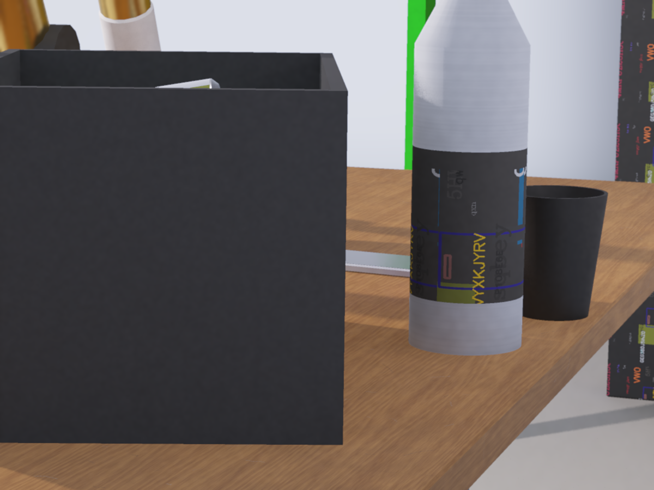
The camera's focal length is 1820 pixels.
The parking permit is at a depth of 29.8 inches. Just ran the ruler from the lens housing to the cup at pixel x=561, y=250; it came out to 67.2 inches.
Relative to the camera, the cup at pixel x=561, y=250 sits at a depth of 67.2 inches.
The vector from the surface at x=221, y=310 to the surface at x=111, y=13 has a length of 40 inches.
